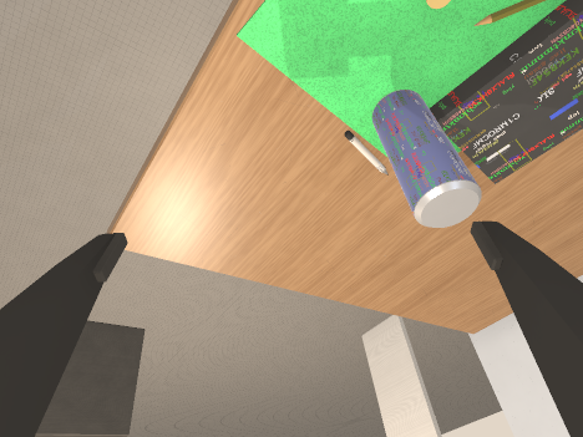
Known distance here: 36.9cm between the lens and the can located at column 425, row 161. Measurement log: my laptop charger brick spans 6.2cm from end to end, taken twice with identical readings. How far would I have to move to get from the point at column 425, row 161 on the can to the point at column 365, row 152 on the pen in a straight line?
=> ~15.1cm
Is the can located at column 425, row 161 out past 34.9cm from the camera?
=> yes
